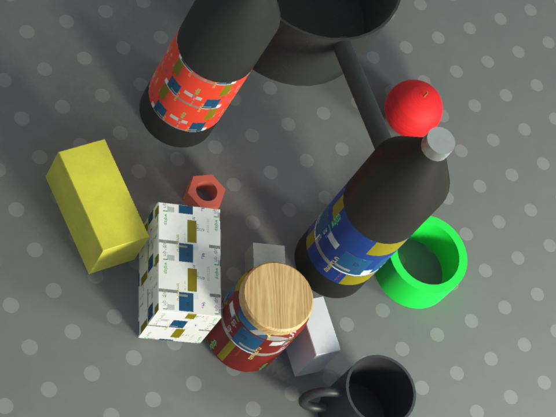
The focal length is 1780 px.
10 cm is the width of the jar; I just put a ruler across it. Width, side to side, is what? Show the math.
Actual size = 10.0 cm (from the question)
No estimate is needed, so the answer is 10.0 cm.
